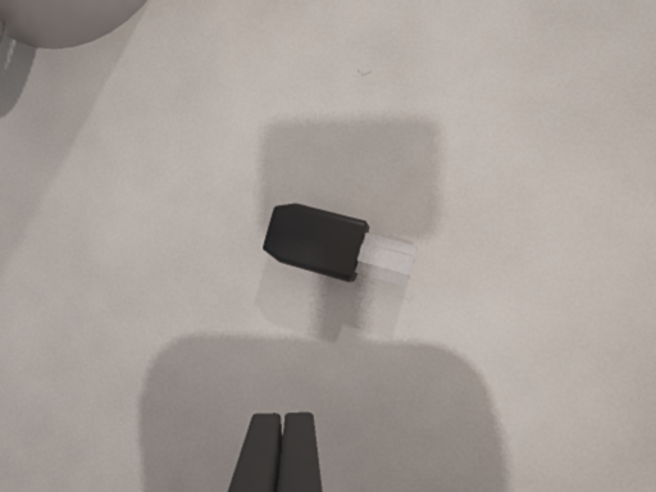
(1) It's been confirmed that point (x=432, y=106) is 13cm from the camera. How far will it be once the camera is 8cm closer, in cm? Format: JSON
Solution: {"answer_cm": 5}
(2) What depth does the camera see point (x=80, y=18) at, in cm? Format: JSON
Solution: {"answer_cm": 14.2}
